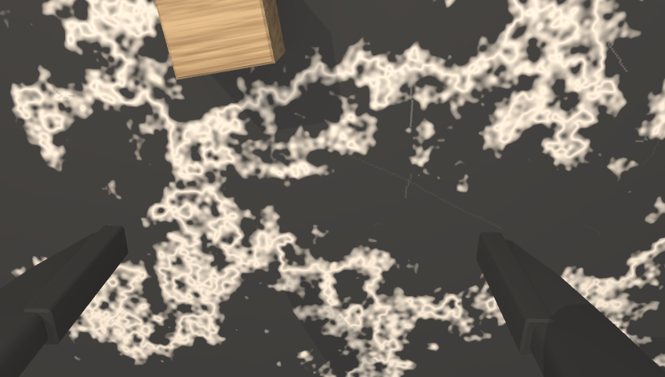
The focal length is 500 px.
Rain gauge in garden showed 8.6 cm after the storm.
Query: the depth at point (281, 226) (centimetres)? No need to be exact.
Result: 20 cm
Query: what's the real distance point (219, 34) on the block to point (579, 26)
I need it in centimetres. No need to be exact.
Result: 12 cm
